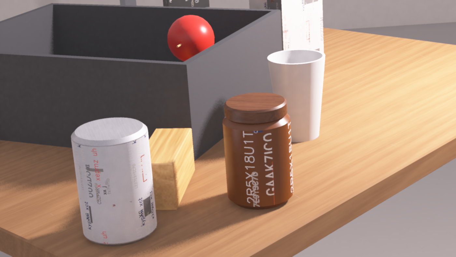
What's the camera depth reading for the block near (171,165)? Its depth is about 913 mm.
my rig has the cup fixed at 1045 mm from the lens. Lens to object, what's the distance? The camera is 1045 mm from the cup.
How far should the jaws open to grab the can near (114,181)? 71 mm
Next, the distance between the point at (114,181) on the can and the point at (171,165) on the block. I get 91 mm.
